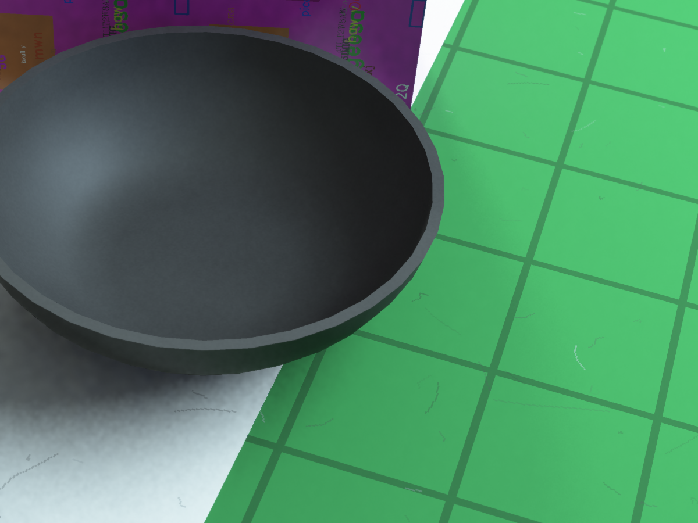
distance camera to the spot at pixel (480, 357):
40.3 centimeters
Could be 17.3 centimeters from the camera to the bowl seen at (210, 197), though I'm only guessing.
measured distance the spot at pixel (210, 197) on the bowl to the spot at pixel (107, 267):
3.8 centimeters
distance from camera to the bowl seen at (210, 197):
43 centimeters
